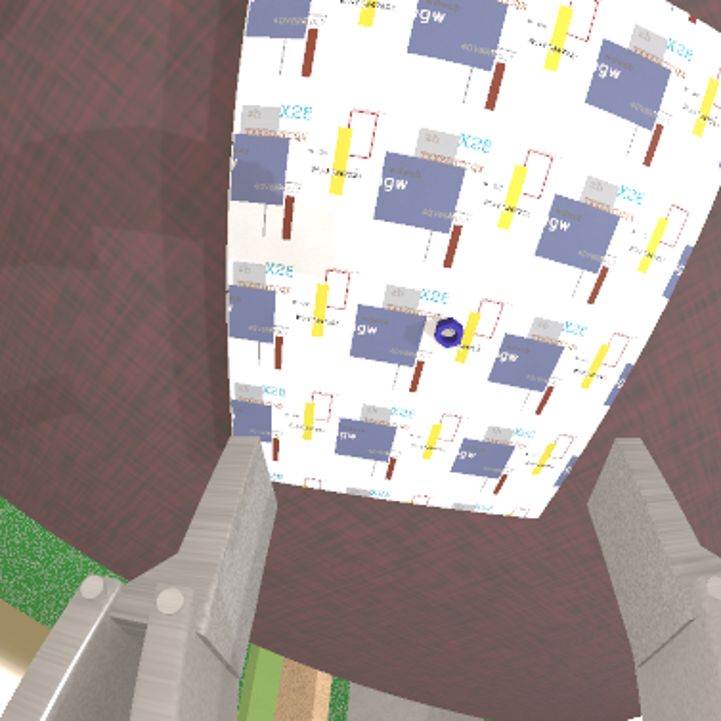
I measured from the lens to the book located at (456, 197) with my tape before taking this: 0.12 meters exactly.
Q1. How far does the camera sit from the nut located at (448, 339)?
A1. About 0.144 meters.

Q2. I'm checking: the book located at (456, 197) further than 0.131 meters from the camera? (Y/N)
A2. N.

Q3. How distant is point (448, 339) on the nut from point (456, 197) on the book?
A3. About 0.046 meters.

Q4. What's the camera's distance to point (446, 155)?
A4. About 0.114 meters.

